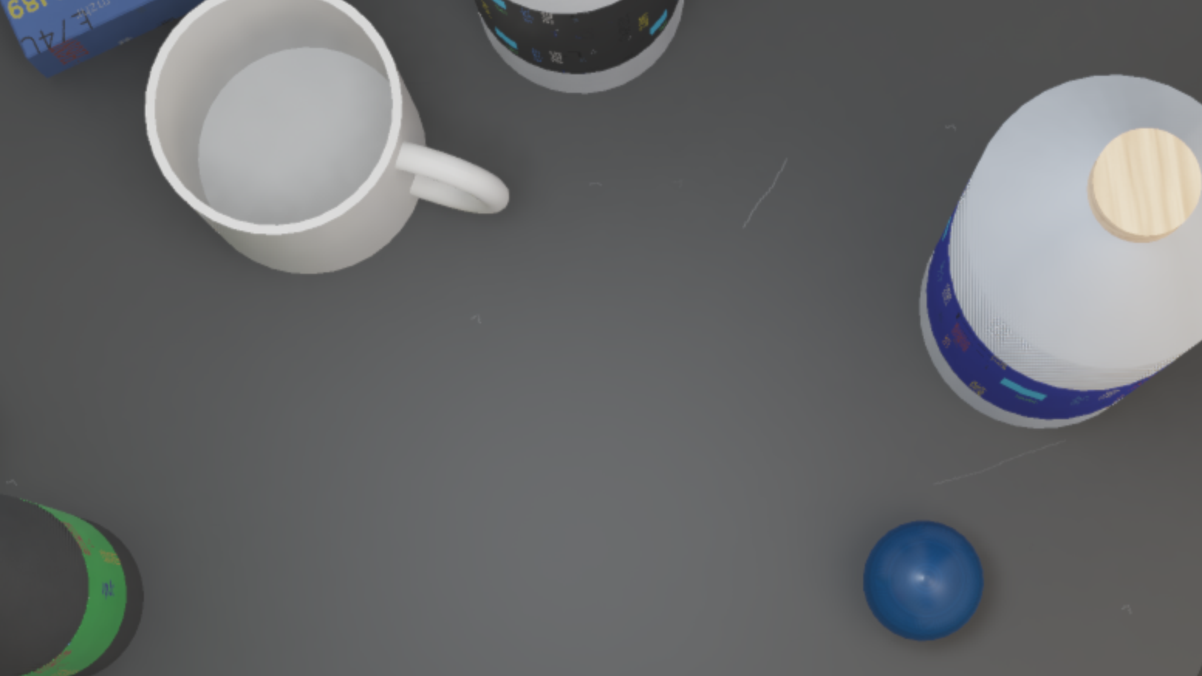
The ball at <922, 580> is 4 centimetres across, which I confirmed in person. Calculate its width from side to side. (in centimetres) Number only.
4
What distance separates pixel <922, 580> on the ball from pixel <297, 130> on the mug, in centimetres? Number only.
27
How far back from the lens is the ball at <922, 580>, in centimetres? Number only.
119
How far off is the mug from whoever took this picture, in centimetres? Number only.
124
